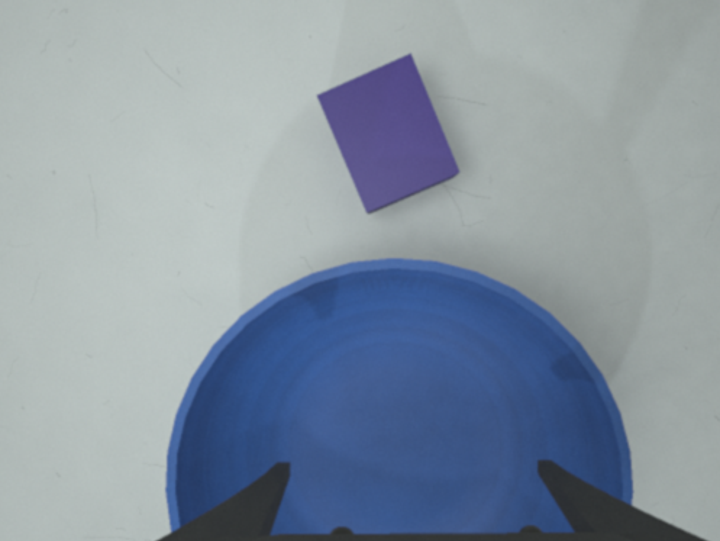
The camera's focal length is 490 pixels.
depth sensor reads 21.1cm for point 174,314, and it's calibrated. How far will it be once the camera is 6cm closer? That would be 15.1cm.
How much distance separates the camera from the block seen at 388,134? The camera is 17.8cm from the block seen at 388,134.
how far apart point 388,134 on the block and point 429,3 6.2cm
